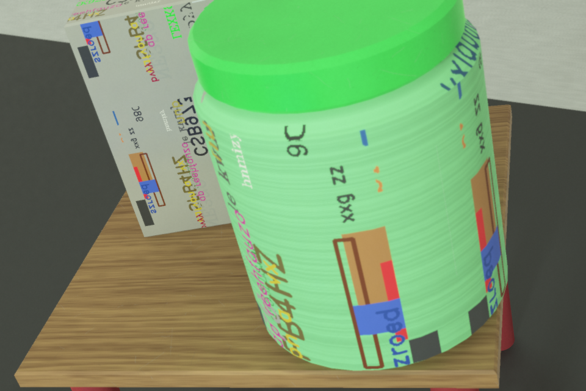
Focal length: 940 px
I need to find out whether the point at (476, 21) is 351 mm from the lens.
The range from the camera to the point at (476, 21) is 2607 mm.
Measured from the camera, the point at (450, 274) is 280 mm away.
